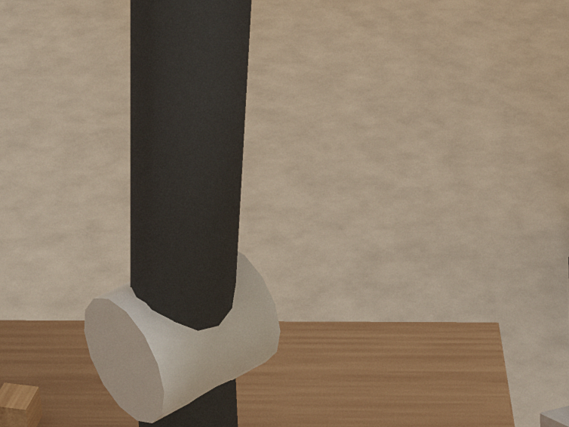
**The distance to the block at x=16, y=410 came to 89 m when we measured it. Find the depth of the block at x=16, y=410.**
Roughly 89 centimetres. The 89 m figure must have the wrong number or unit.

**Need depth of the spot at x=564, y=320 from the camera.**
237 centimetres

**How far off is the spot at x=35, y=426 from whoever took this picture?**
91 centimetres

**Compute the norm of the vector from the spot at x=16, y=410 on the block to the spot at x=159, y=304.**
25 centimetres

